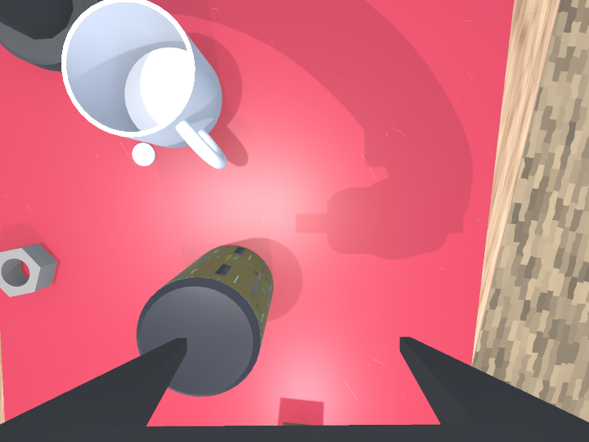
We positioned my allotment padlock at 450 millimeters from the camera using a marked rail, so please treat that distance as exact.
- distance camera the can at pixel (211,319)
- The depth is 200 millimeters.
